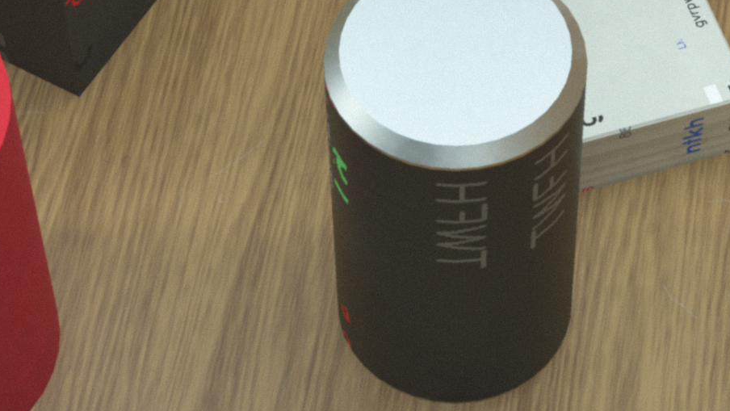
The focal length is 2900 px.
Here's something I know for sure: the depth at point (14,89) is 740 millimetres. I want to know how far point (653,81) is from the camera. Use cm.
70.8 cm
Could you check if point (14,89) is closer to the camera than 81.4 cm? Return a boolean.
True
